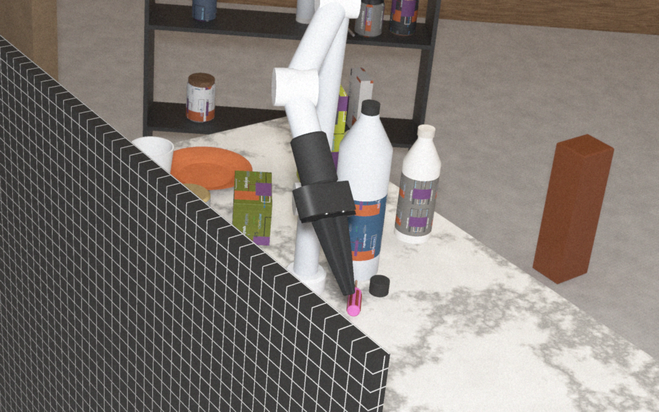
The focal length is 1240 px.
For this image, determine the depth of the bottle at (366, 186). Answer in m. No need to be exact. Close to 2 metres.
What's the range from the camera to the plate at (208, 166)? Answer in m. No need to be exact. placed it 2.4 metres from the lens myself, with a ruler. Based on your figure, 2.4 metres.
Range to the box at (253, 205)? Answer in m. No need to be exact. 2.1 metres.
